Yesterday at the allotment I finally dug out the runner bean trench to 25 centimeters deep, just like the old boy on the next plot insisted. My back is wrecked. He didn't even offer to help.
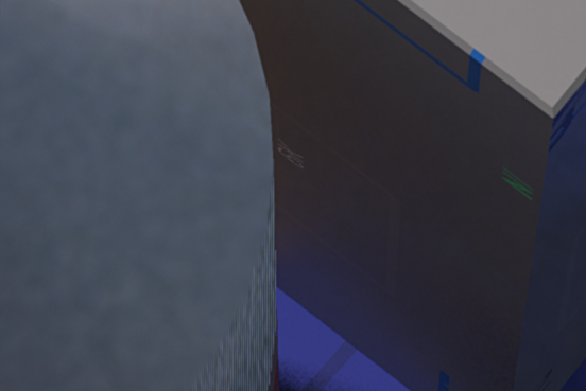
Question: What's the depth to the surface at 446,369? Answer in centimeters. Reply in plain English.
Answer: 87.3 cm.

